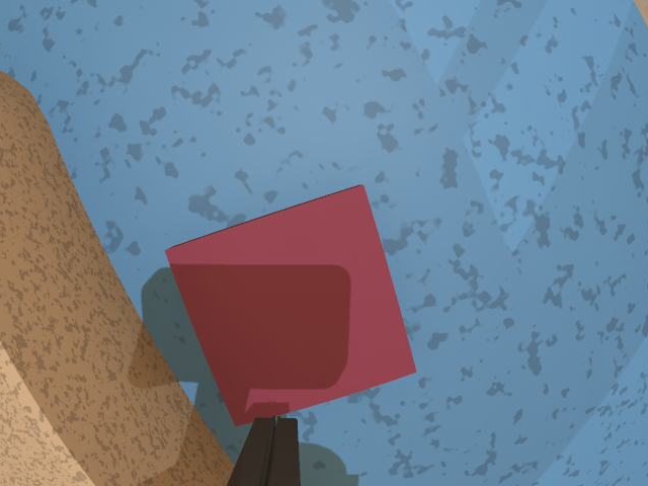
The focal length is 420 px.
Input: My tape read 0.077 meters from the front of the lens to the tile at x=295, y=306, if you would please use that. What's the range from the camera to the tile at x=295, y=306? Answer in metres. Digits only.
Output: 0.077
